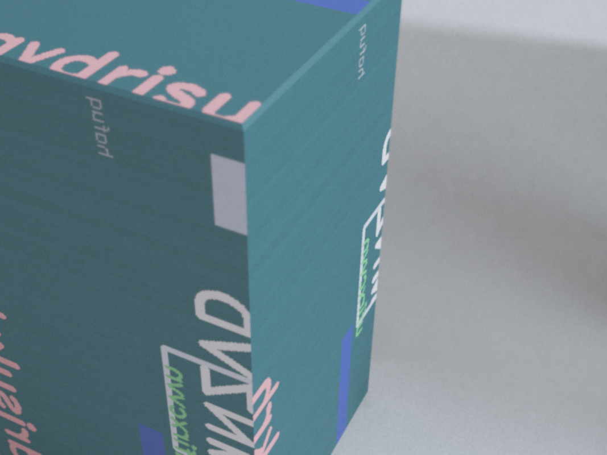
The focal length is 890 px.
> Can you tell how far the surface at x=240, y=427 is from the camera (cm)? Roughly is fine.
The z-distance from the camera to the surface at x=240, y=427 is 18 cm.
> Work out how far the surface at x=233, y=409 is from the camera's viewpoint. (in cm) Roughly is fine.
The camera depth at the surface at x=233, y=409 is 17 cm.
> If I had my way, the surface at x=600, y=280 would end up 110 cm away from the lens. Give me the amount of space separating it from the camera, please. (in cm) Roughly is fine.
The distance between the lens and the surface at x=600, y=280 is 29 cm.
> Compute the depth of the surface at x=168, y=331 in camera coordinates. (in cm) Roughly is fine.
The camera is separated from the surface at x=168, y=331 by 17 cm.
